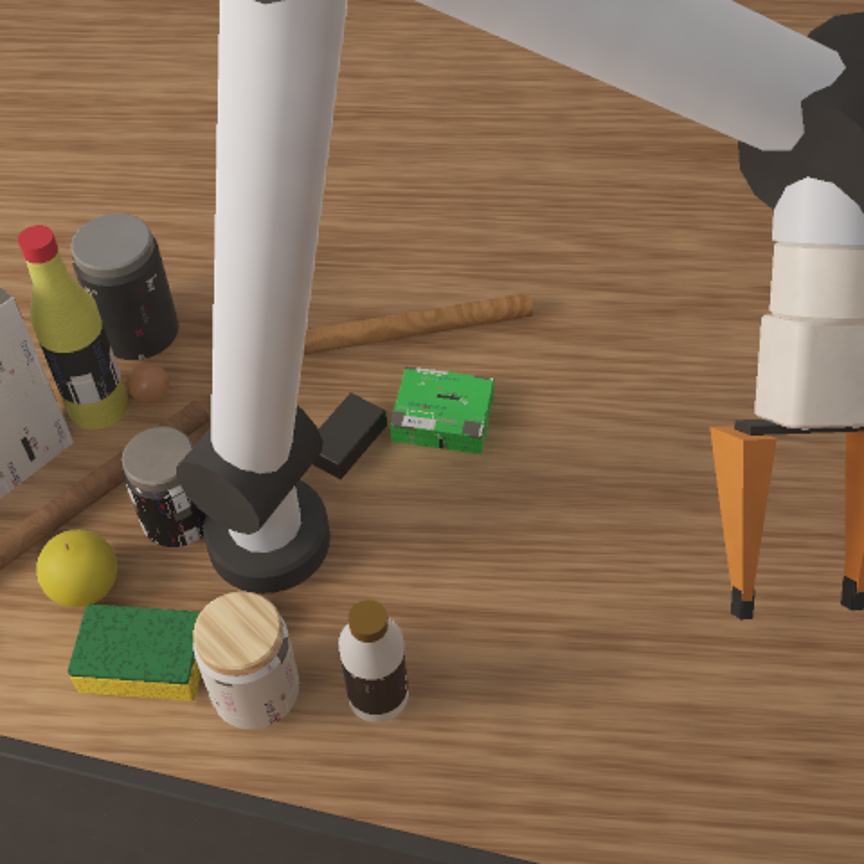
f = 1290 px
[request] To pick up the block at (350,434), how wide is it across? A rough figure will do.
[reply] 2 inches.
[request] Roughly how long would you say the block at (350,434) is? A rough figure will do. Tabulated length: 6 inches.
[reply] 6 inches.
